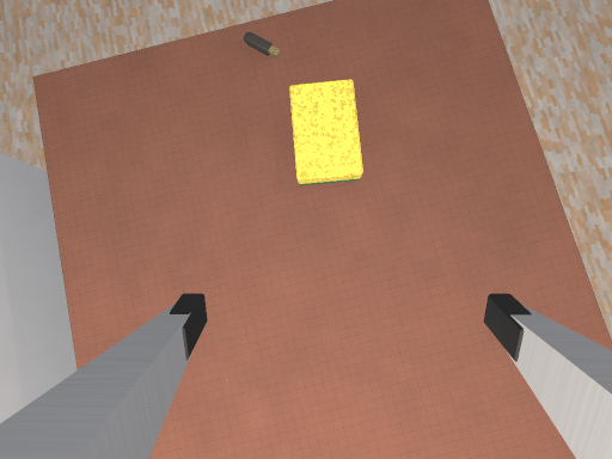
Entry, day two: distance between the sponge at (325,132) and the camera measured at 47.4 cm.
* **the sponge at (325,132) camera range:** 47.4 cm.
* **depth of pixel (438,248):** 48 cm.
